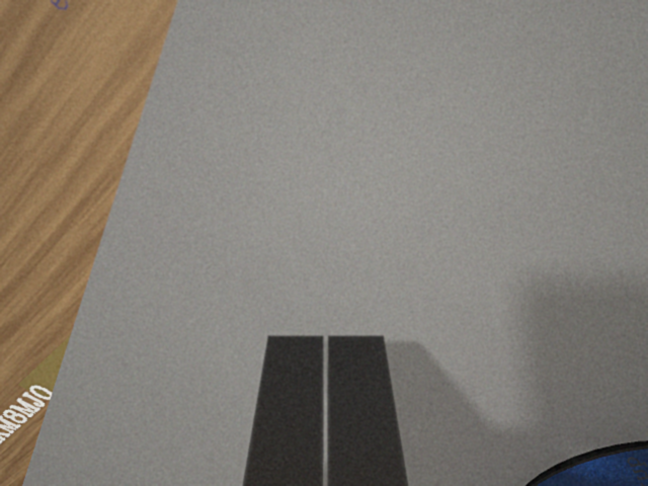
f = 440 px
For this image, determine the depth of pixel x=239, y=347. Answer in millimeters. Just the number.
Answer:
118
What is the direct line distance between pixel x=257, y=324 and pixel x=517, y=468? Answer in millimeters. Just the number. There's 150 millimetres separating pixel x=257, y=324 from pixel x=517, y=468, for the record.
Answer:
150
